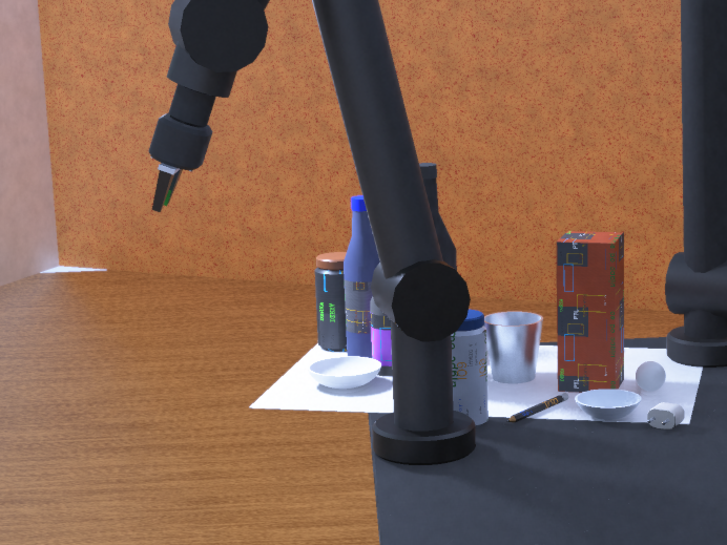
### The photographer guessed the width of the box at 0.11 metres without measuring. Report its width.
0.09 metres.

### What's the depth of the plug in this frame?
2.12 metres.

